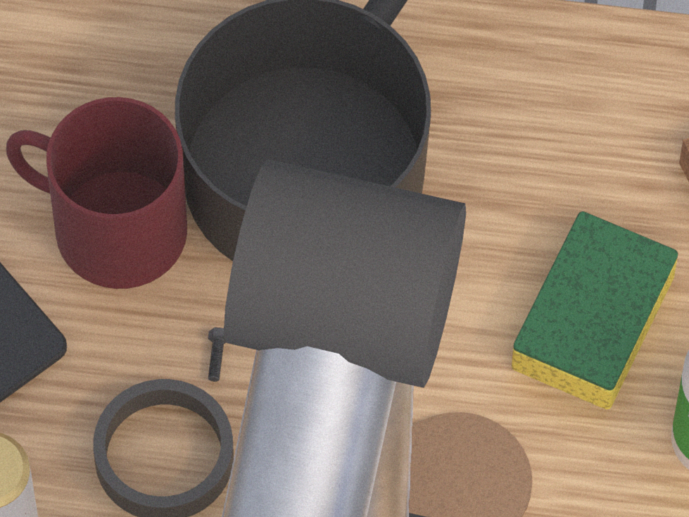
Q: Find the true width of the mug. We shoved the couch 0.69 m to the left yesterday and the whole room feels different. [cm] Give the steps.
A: Distance: about 276.9 cm
Opposite edges: (54, 219), (183, 165)
Size in the image = sqrt((183 - 54)^2 + (219 - 165)^2) = 140 px
Focal length: about 4210 px
Real size = distance * size in the image / focal length = 276.9 * 140 / 4210 = 9.2 cm
